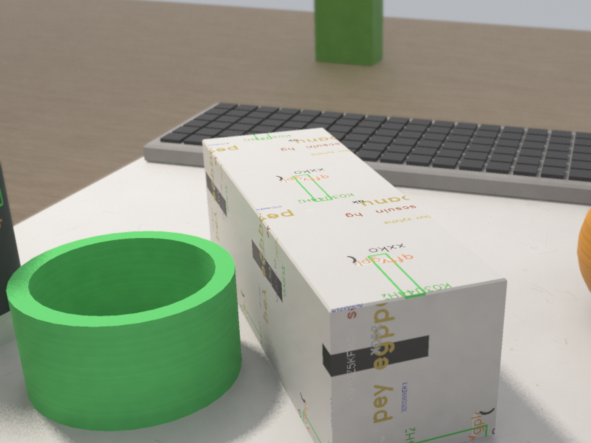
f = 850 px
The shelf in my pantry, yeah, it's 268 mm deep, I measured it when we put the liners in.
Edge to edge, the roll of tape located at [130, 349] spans 88 mm.
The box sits 295 mm from the camera.
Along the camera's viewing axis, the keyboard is 624 mm out.
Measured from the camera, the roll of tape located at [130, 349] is 326 mm away.
